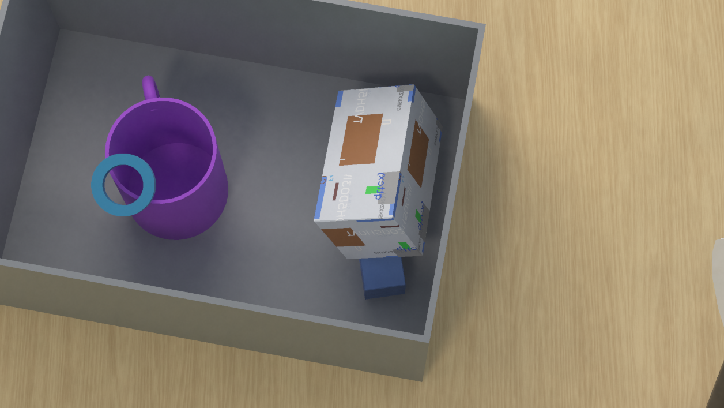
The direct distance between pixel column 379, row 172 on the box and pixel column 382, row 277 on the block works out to 10cm.
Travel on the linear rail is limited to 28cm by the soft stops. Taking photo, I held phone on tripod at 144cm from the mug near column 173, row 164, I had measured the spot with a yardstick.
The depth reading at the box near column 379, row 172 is 133cm.
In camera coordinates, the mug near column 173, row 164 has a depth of 144cm.
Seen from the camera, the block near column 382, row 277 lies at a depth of 138cm.
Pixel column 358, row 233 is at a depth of 134cm.
